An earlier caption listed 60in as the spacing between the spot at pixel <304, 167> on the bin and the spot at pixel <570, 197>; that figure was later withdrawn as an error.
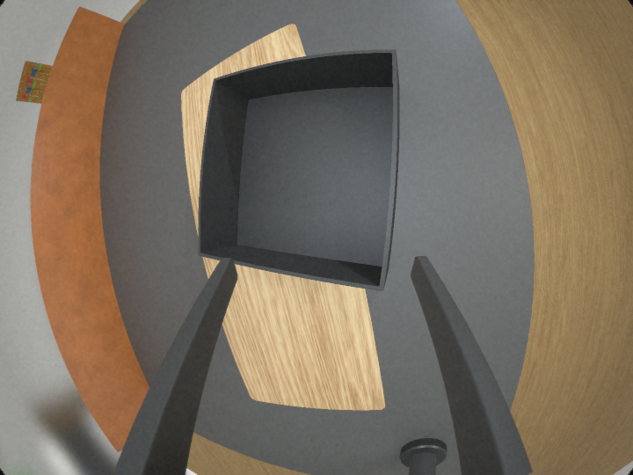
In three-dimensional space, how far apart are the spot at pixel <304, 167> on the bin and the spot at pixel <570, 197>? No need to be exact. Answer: around 58in
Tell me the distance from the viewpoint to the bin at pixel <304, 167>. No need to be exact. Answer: around 12in
